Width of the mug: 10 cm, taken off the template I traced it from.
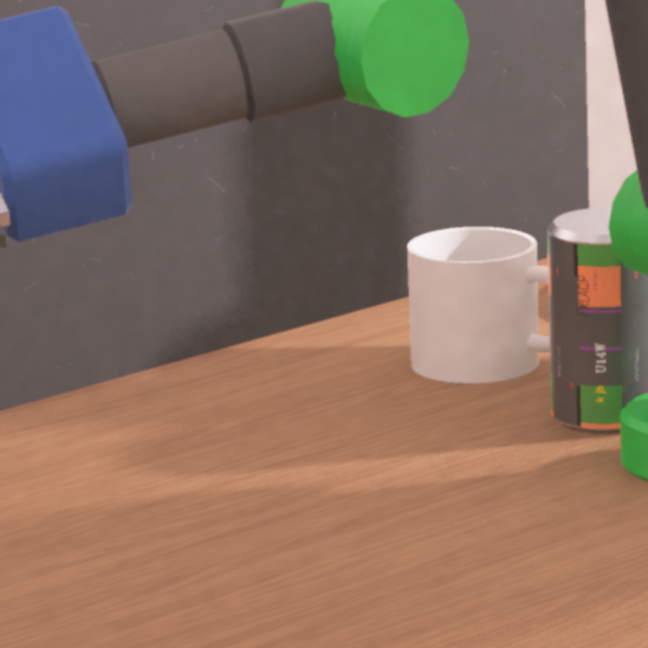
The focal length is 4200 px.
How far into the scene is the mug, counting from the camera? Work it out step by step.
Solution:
Physical span = 10.0 cm (from the question)
Edge pixels: (410, 306), (537, 303)
Span in the image = √((537 − 410)² + (306 − 303)²) = 127 px
Depth = focal length × physical span ÷ span in the image = 4200 × 10.0 ÷ 127 = 330.7 cm
